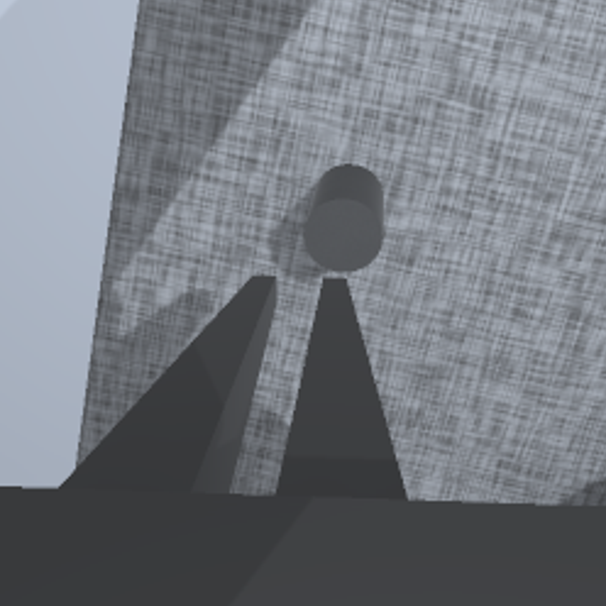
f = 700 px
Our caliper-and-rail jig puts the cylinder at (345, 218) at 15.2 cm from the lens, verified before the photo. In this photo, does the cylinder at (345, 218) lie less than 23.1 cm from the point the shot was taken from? Yes.
